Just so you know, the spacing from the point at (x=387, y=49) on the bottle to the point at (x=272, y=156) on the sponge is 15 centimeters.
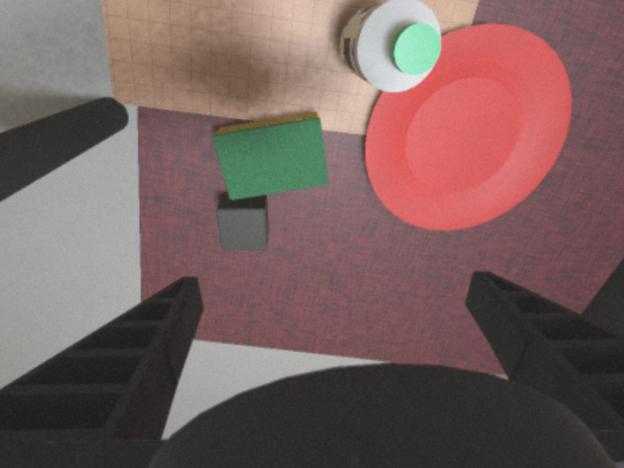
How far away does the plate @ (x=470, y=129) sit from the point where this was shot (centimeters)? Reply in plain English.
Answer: Measured from the camera, the plate @ (x=470, y=129) is 38 cm away.
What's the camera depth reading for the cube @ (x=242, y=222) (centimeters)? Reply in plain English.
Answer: The camera is separated from the cube @ (x=242, y=222) by 36.7 cm.
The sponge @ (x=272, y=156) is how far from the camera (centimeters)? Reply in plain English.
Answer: The sponge @ (x=272, y=156) has a depth from the camera of 34.8 cm.
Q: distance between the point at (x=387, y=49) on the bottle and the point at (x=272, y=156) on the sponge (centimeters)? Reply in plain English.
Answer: The point at (x=387, y=49) on the bottle and the point at (x=272, y=156) on the sponge are 15 cm apart.
